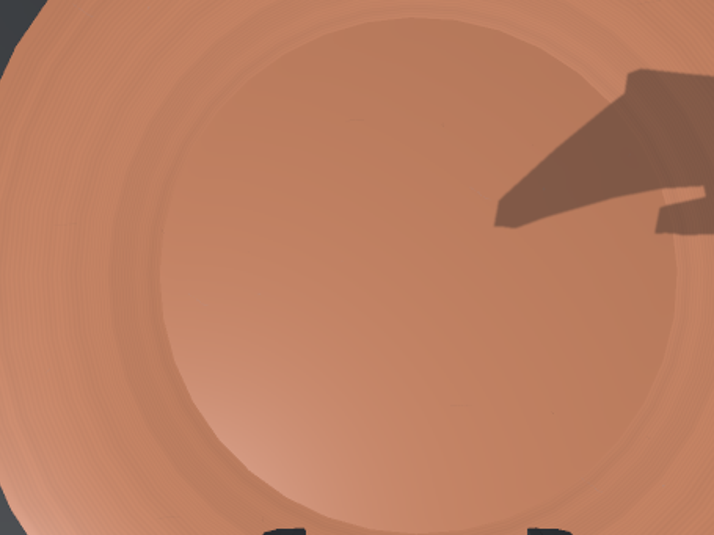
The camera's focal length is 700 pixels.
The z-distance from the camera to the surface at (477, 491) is 20.8 cm.
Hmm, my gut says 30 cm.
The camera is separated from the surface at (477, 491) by 20.8 cm.
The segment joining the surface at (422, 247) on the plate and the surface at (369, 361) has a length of 3.8 cm.
